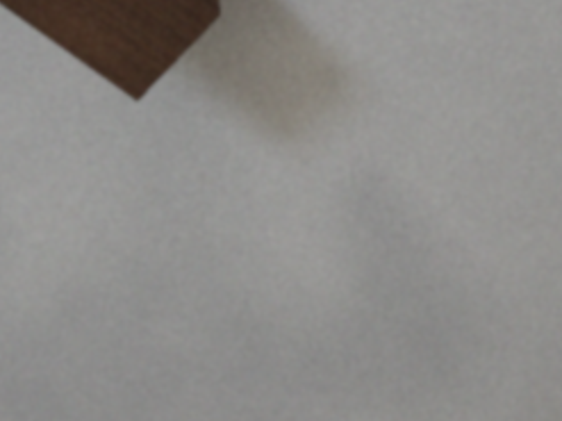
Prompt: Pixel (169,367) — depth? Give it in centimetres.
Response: 43.1 cm

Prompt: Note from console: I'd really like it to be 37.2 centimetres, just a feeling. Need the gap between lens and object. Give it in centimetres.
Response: 43.1 cm

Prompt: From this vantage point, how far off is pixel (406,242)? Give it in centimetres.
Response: 39.7 cm

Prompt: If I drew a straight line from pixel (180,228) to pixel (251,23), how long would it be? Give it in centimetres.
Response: 8.8 cm

